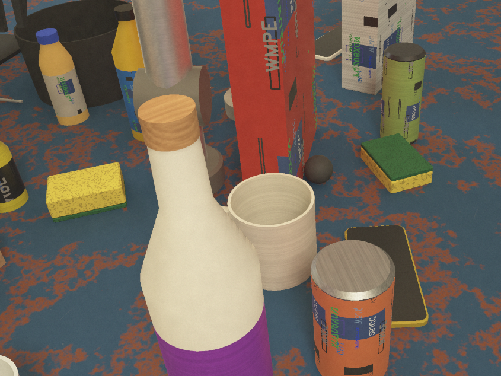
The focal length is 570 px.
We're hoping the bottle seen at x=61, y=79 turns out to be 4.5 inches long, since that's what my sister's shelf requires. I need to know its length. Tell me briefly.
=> around 5.8 inches
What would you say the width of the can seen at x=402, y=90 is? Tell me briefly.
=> 2 inches, roughly.
